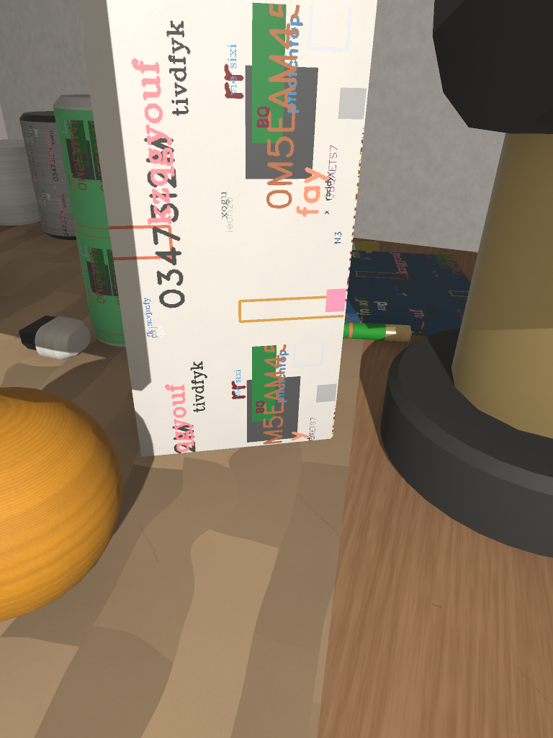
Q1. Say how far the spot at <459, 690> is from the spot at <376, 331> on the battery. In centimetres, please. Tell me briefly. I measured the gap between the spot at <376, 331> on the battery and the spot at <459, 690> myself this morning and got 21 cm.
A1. 21 cm

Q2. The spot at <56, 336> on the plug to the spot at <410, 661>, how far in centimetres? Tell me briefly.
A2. 23.4 cm

